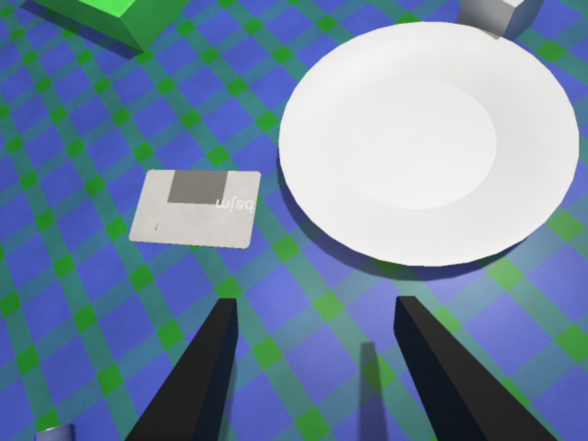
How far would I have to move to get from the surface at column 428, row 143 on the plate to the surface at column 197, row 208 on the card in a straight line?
155 mm
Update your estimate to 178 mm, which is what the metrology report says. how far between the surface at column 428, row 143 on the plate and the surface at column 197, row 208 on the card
178 mm
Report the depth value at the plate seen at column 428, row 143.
252 mm
